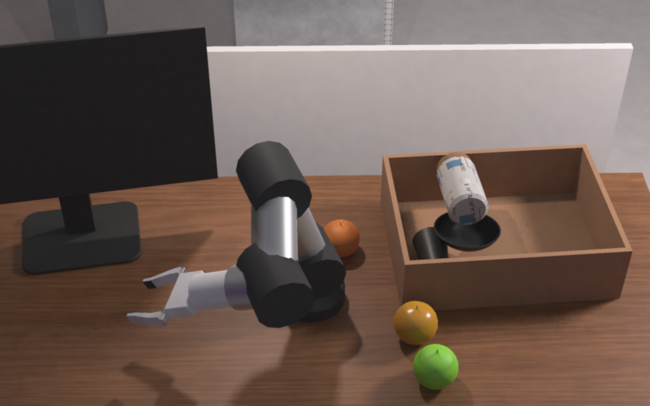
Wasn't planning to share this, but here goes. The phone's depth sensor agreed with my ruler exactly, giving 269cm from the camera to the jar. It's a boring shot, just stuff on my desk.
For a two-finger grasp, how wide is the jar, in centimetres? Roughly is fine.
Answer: 10
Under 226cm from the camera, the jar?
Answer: no
